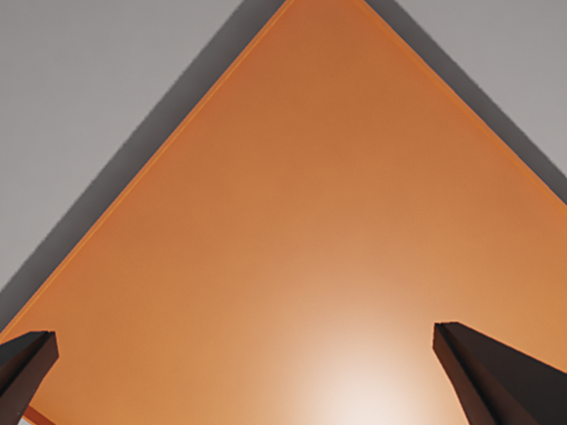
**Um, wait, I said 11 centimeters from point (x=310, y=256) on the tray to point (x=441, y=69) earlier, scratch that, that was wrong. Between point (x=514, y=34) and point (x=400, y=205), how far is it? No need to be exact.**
Roughly 10 centimeters.

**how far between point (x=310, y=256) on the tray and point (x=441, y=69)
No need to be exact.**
Roughly 12 centimeters.

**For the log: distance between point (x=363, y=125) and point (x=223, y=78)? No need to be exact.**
Roughly 8 centimeters.

